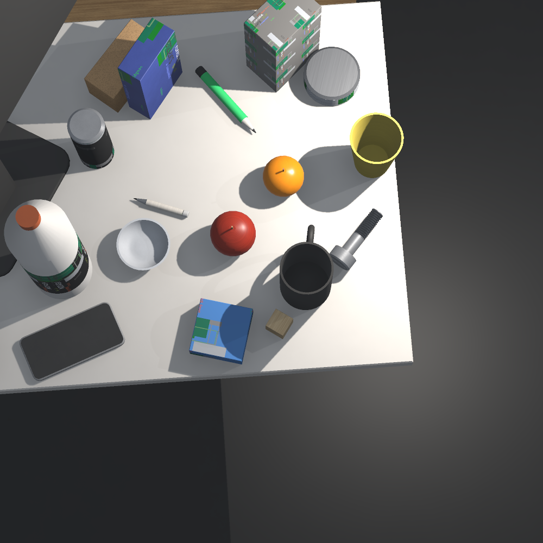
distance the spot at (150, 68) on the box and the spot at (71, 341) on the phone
0.41 meters.

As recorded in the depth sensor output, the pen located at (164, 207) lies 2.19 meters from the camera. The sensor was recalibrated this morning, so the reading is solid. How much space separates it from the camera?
2.19 meters.

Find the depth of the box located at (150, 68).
2.08 meters.

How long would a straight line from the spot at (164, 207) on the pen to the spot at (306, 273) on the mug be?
0.23 meters.

